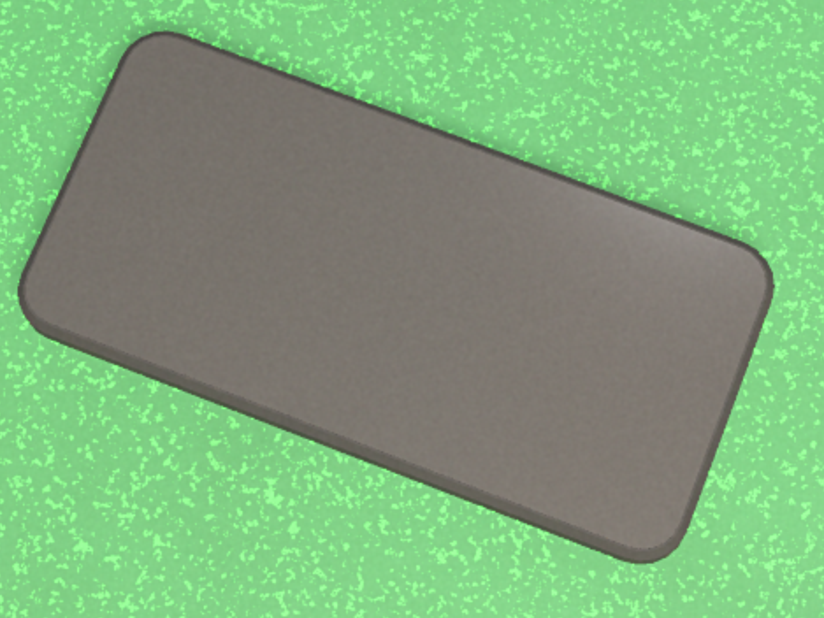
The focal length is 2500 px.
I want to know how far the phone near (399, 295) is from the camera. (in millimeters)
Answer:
About 505 millimetres.
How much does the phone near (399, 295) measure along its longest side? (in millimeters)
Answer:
About 143 millimetres.
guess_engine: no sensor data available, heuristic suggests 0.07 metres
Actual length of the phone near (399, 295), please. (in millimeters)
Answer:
About 143 millimetres.
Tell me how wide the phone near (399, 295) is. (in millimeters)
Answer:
About 69 millimetres.
